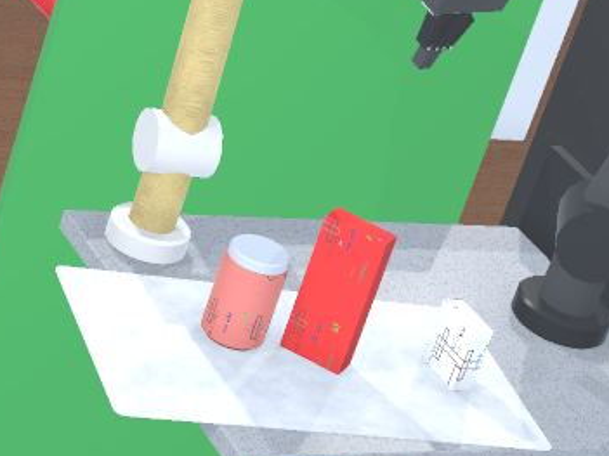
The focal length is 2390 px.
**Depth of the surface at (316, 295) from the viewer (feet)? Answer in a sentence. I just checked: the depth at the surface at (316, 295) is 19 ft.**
Measured from the camera, the surface at (316, 295) is 19 ft away.

